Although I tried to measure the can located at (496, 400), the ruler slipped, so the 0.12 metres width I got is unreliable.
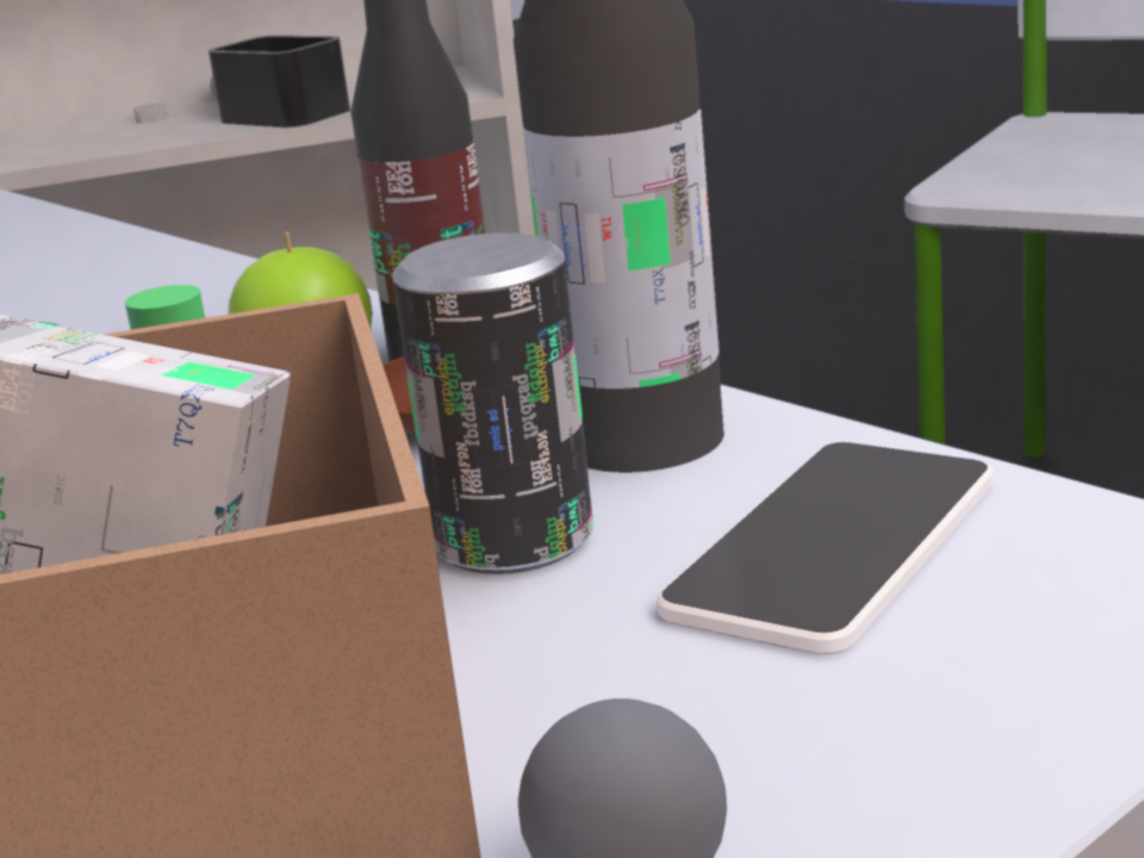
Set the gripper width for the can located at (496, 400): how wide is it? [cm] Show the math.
Distance ≈ 65.2 cm
Endpoints: (412, 413), (578, 394)
Size in the image = √((578 − 412)² + (413 − 394)²) = 167 px
Focal length ≈ 1690 px
True size = distance × size in the image ÷ focal length = 65.2 × 167 ÷ 1690 = 6.4 cm
